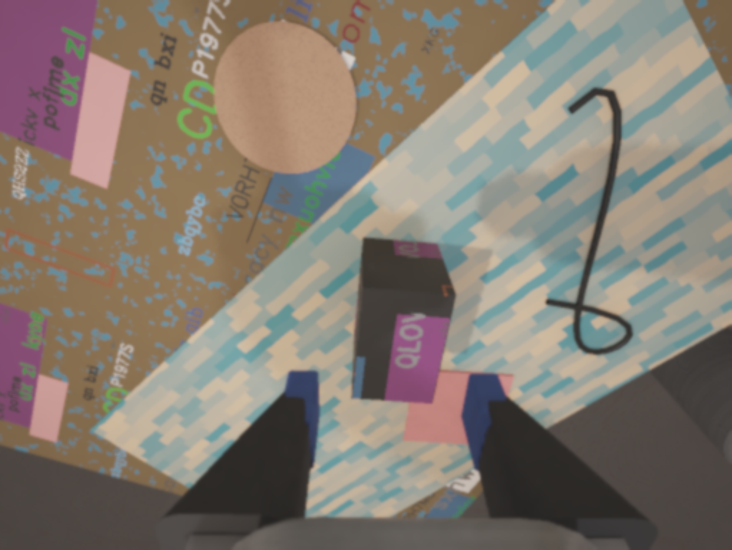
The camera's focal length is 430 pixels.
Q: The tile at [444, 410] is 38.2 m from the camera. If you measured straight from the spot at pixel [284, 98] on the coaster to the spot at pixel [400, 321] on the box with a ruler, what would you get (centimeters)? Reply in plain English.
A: 15.3 centimeters or so.
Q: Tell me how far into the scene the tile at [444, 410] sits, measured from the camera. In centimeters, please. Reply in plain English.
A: Roughly 38.2 centimeters. The 38.2 m figure must have the wrong number or unit.
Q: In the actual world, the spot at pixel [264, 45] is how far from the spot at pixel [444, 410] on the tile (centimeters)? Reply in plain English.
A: Approximately 31.3 centimeters.
